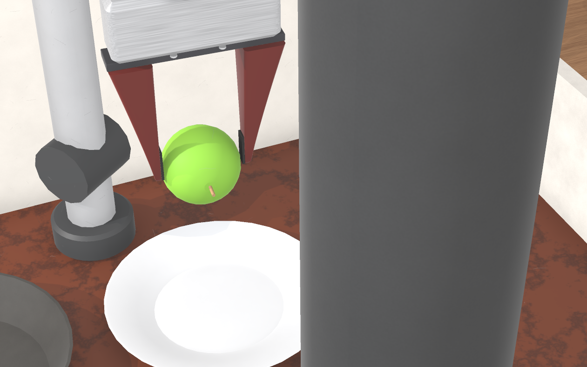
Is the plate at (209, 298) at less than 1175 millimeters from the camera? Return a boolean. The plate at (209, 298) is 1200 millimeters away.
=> false
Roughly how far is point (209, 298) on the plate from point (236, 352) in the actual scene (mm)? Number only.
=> 88
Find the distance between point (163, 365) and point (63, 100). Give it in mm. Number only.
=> 287
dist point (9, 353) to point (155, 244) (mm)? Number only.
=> 202
